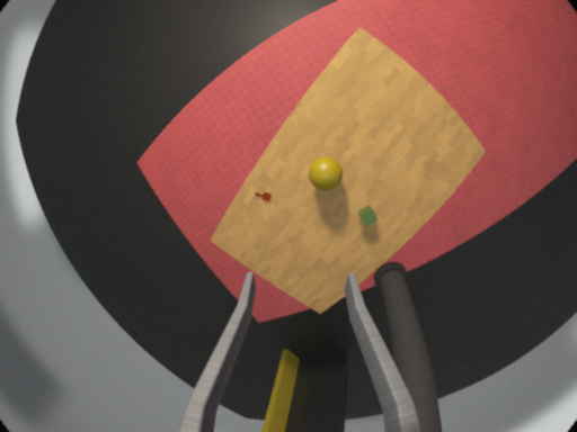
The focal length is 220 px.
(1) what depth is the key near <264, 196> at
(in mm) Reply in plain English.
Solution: 493 mm.
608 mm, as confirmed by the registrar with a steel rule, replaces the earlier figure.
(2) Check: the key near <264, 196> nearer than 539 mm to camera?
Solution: No.
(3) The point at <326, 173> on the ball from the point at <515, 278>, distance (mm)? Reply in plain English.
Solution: It comes to 2809 mm.
